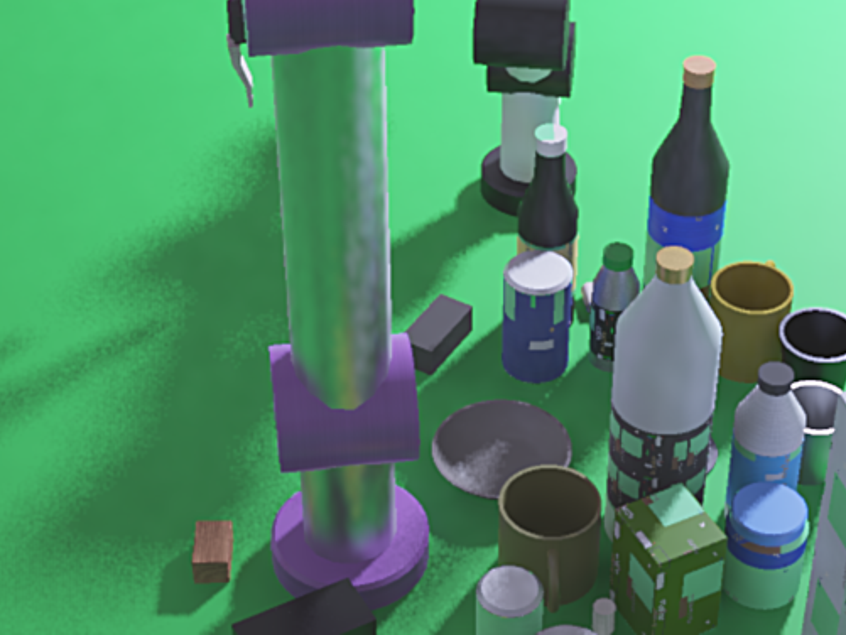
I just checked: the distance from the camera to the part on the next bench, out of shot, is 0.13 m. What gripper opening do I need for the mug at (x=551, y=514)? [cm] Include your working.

Distance ≈ 173.5 cm
Opposite edges: (498, 538), (598, 538)
Span in pixels = 598 - 498 = 100 px
Focal length ≈ 2020 px
True span = distance * span in pixels / focal length = 173.5 * 100 / 2020 = 8.6 cm
